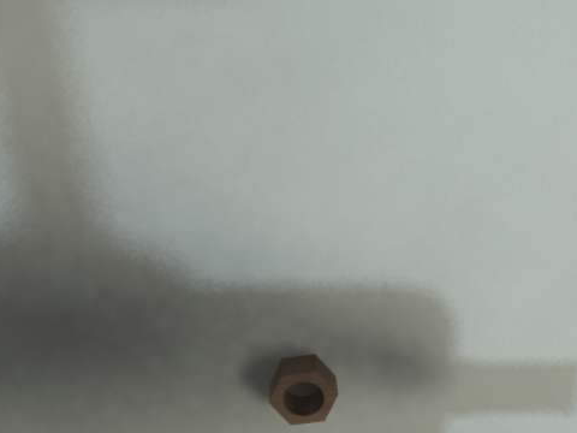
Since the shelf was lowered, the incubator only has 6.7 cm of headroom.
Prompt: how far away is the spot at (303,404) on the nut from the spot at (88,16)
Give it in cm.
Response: Roughly 9 cm.

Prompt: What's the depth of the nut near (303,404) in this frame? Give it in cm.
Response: That's 14.1 cm.

